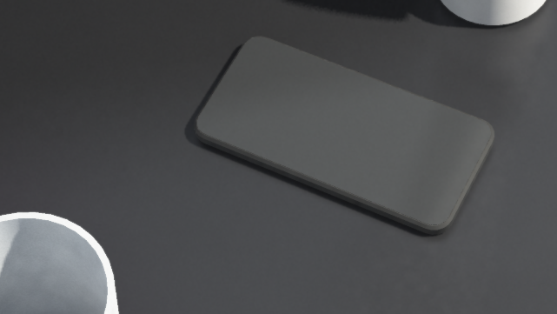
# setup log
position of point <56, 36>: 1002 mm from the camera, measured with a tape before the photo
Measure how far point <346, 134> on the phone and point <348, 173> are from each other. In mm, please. 28
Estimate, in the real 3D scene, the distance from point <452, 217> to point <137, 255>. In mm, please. 190
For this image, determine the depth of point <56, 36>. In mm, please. 1002
